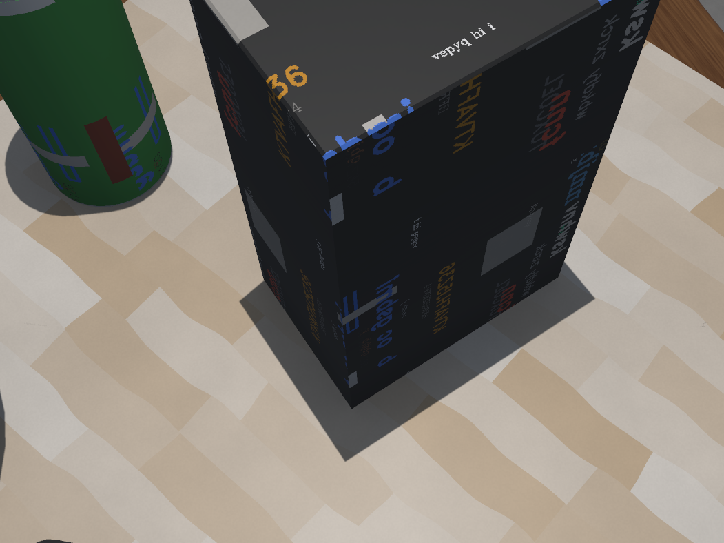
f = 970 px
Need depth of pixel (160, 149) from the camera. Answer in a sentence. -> Relative to the camera, pixel (160, 149) sits at a depth of 40.5cm.
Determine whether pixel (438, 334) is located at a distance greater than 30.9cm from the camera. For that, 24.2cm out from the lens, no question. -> Nope.
